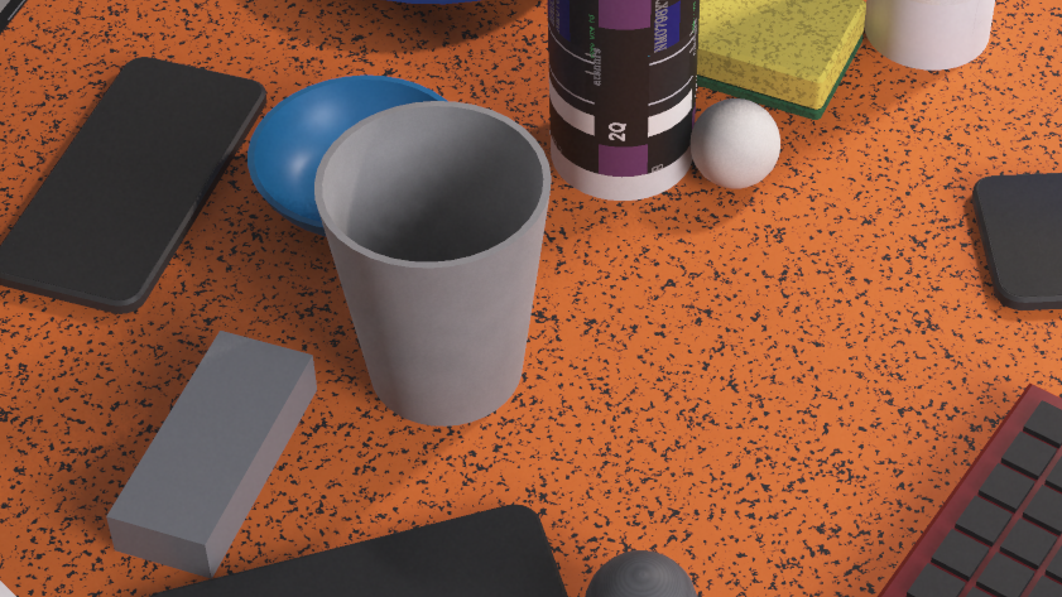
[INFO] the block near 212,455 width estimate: 46 millimetres
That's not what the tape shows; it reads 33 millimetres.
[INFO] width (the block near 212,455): 33 millimetres
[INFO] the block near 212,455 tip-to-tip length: 73 millimetres
